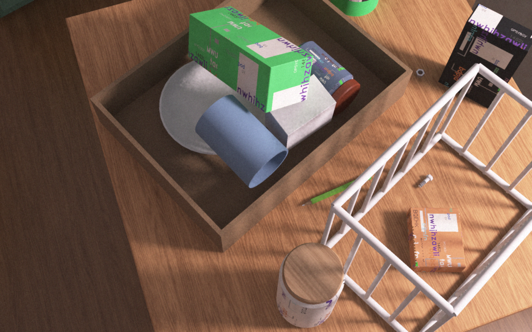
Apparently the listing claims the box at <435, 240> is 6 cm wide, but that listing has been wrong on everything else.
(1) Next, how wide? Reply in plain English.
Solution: About 8 cm.
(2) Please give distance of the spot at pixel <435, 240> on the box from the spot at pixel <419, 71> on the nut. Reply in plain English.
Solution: Around 31 cm.
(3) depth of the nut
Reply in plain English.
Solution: 112 cm from the camera.
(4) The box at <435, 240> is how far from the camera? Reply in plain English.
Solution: It's about 97 cm away.
